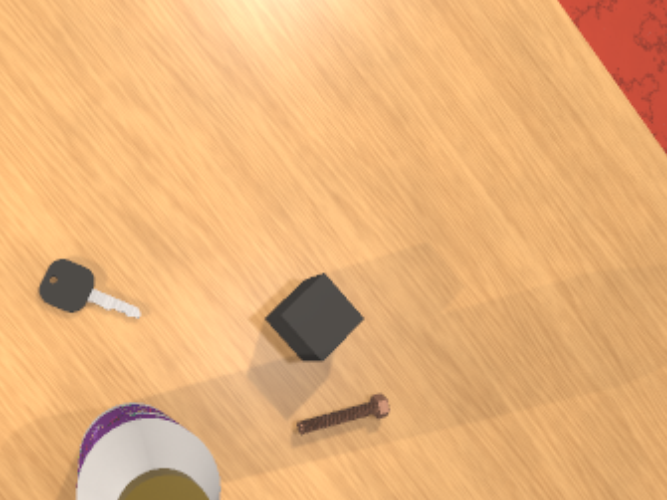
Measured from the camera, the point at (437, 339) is 41.5 centimetres away.
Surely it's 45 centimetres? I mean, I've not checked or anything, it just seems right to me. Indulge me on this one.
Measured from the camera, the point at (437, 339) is 41.5 centimetres away.
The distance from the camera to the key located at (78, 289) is 33.9 centimetres.
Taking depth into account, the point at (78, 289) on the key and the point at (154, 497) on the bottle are 17.6 centimetres apart.
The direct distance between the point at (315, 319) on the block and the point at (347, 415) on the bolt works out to 6.5 centimetres.
